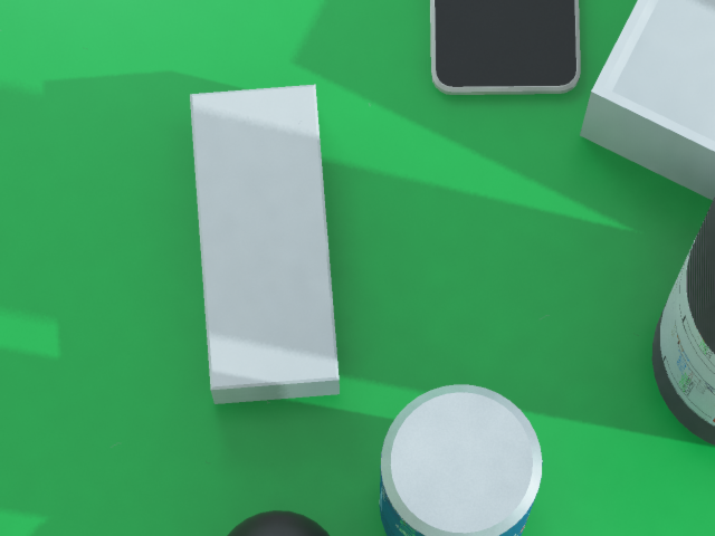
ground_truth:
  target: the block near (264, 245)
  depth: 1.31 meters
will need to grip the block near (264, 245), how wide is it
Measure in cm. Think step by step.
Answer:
Distance from the camera = 131.0 cm (your figure)
Edge pixels: (202, 249), (327, 239)
Size in pixels = sqrt((327 - 202)^2 + (249 - 239)^2) = 125 px
Focal length ≈ 3170 px
Physical size = distance from the camera * size in pixels / focal length = 131.0 * 125 / 3170 = 5.2 cm
